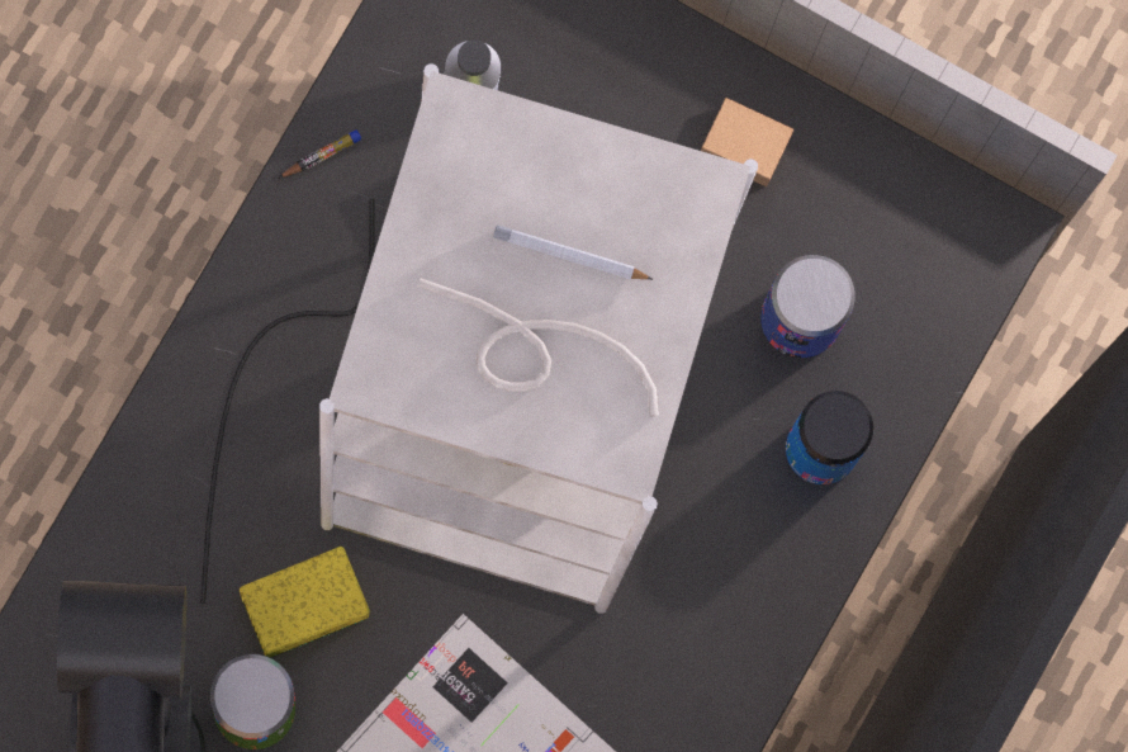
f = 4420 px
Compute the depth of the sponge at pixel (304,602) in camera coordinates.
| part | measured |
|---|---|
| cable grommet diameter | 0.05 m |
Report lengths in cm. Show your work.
Real size ≈ 6.8 cm
Endpoints: (290, 568), (319, 638)
Apparent size = √((319 - 290)² + (638 - 568)²) = 76 px
Distance = focal length × real size / apparent size = 4420 × 6.8 / 76 = 395.5 cm
